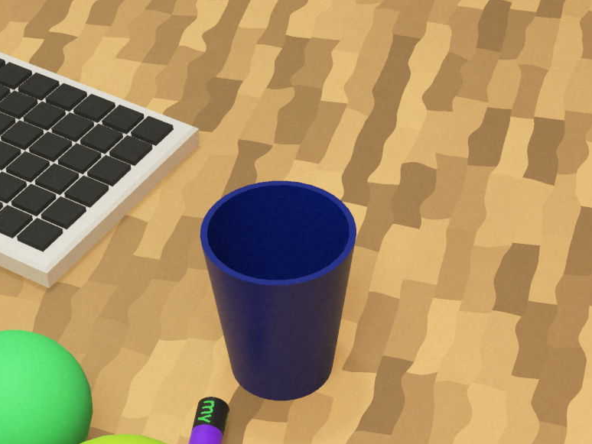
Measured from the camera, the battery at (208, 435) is 0.71 meters away.
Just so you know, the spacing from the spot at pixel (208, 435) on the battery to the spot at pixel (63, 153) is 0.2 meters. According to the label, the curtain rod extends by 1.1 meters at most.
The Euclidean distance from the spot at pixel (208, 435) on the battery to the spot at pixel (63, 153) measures 0.2 meters.
